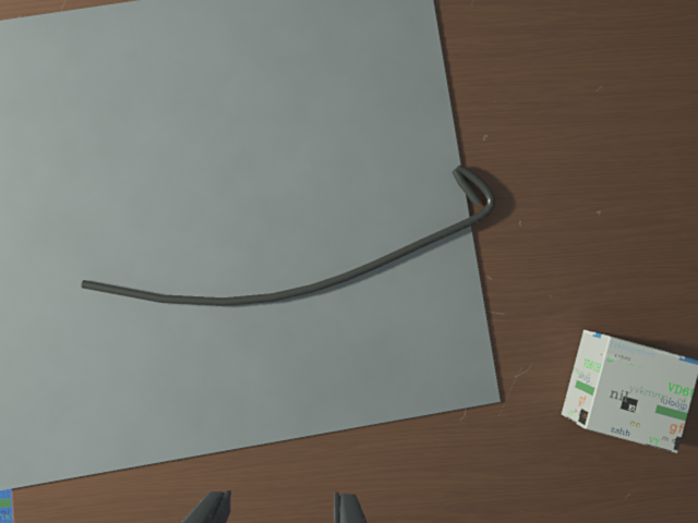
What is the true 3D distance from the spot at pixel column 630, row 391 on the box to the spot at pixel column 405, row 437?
6 inches
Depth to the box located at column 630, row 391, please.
16.1 inches
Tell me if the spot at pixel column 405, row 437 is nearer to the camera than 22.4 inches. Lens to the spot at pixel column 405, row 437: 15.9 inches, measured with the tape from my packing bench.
yes
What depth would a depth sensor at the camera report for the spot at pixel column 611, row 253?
16.2 inches
